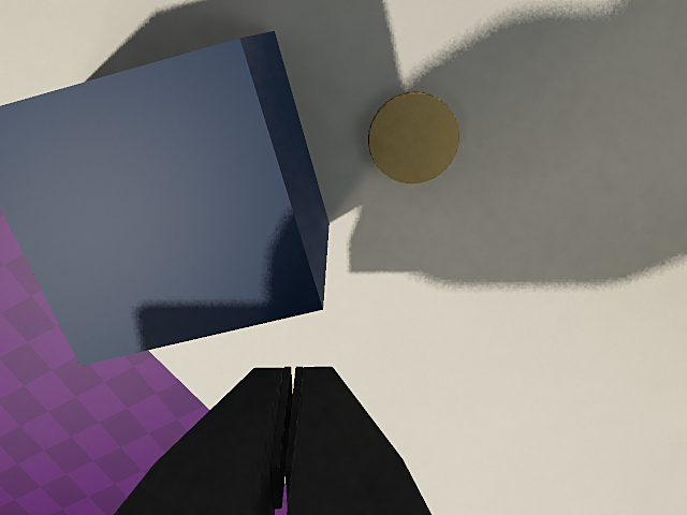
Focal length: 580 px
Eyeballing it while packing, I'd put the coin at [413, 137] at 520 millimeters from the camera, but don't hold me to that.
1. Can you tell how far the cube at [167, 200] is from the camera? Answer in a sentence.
The distance from the camera to the cube at [167, 200] is 106 millimeters.
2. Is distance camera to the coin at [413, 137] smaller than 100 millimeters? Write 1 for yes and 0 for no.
0
